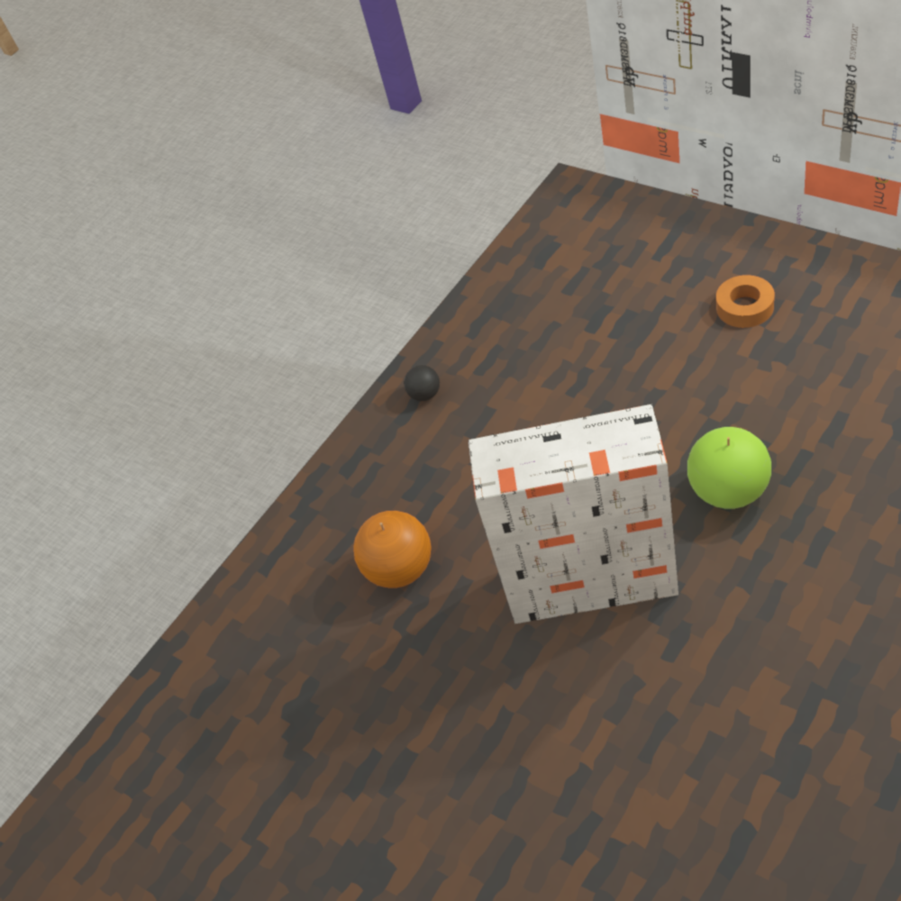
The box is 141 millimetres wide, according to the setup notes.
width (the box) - 141 millimetres
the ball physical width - 35 millimetres
